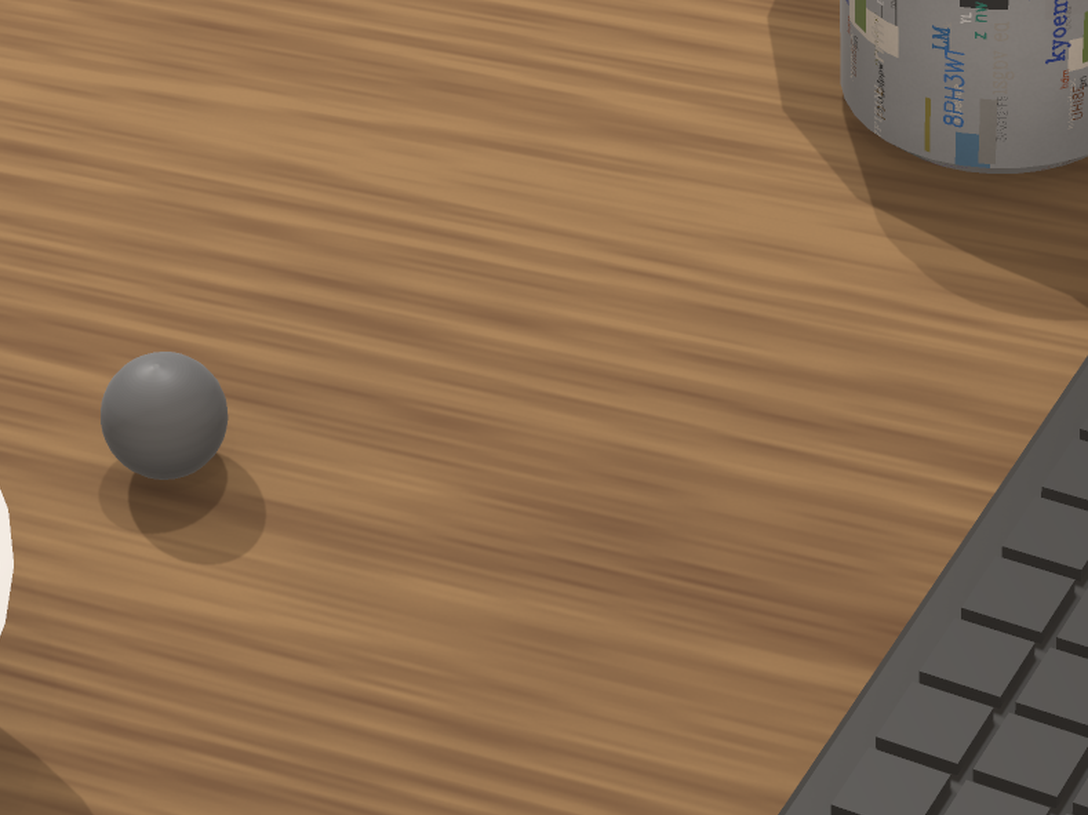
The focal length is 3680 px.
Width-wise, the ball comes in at 26 mm.
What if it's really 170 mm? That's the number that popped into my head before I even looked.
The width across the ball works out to 26 mm.
